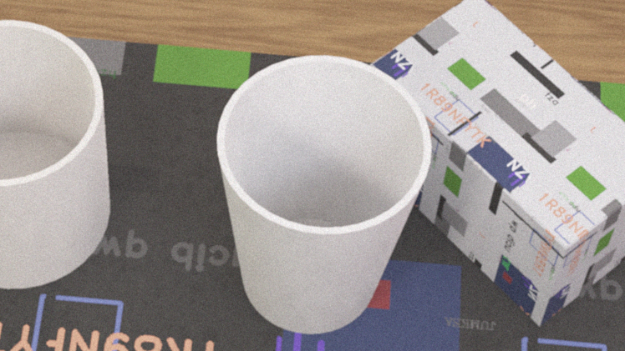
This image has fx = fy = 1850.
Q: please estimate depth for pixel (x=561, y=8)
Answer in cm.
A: 208.6 centimetres.
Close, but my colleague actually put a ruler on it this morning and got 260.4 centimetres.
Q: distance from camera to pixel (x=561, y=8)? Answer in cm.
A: 260.4 centimetres.
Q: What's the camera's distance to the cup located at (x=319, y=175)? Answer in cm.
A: 106.8 centimetres.
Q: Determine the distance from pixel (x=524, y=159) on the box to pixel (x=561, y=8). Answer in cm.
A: 160.8 centimetres.
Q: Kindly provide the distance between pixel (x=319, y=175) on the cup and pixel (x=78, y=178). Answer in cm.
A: 14.5 centimetres.
